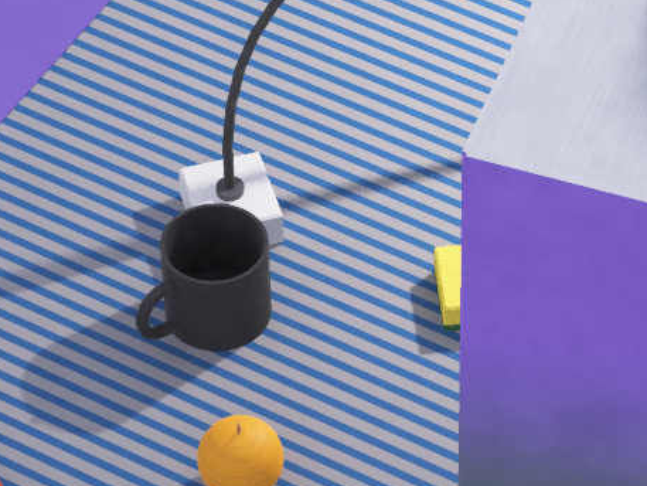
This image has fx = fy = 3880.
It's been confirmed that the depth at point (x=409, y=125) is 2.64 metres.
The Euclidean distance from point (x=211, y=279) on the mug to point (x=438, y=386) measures 0.17 metres.
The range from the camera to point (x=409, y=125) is 2.64 metres.
